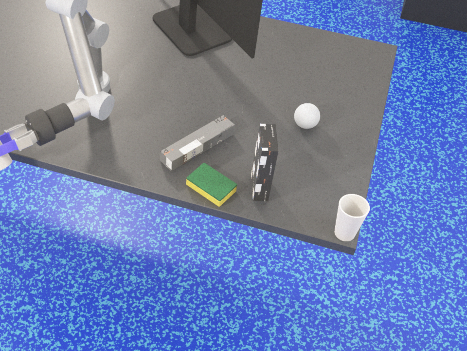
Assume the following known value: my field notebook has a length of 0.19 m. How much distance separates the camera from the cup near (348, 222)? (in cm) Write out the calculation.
True size ≈ 10.9 cm
Opposite edges: (338, 238), (359, 195)
Size in pixels = √((359 - 338)² + (238 - 195)²) = 48 px
Focal length ≈ 730 px
Depth = focal length × true size / size in pixels = 730 × 10.9 / 48 = 165.8 cm
